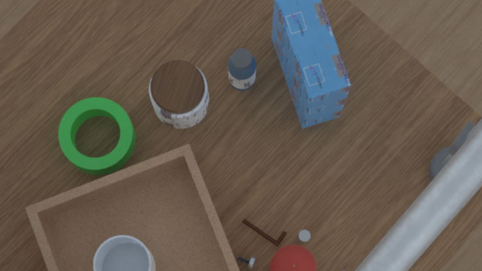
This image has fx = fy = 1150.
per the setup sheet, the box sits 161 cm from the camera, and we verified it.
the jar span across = 8 cm.
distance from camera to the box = 161 cm.
